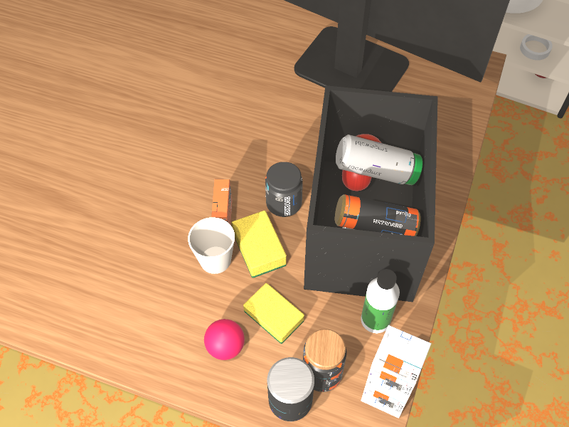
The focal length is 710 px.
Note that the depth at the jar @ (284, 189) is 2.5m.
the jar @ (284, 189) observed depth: 2.5m
